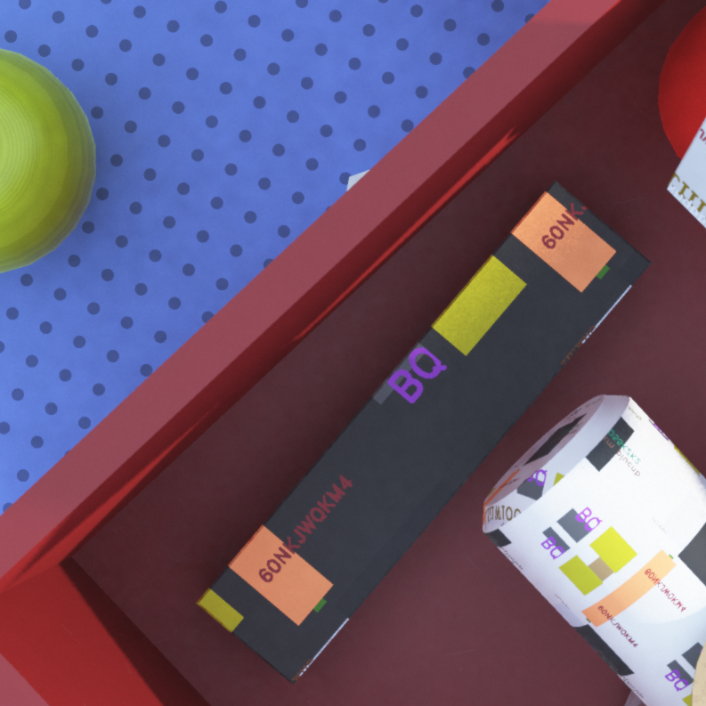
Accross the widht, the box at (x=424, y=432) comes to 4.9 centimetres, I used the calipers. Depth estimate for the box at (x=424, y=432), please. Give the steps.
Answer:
Real span = 4.9 cm (given)
Endpoints: (376, 392), (471, 473)
Span in the image = sqrt((471 - 376)^2 + (473 - 392)^2) = 125 px
Focal length: about 1840 px
Depth = focal length * real span / span in the image = 1840 * 4.9 / 125 = 72.1 cm
